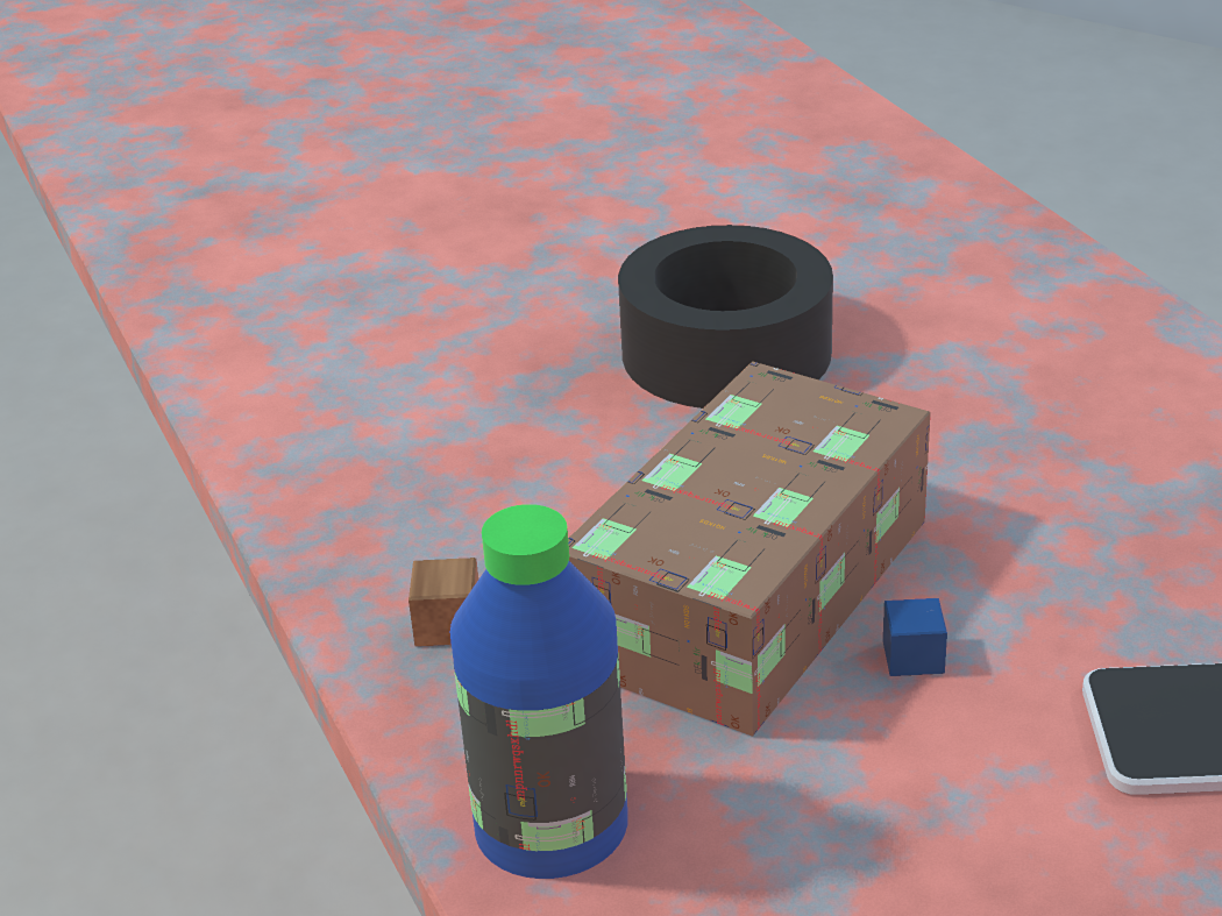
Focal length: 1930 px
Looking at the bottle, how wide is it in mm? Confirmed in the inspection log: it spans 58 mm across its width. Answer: 58
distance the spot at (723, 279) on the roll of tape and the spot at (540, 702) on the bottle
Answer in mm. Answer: 428
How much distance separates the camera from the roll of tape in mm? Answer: 1065
